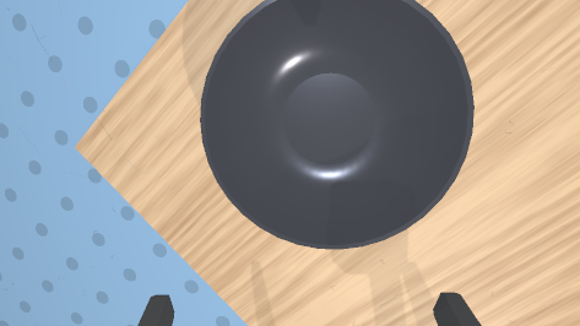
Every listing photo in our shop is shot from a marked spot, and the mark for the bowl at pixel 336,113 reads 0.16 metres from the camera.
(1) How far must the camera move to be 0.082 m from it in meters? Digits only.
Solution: 0.078
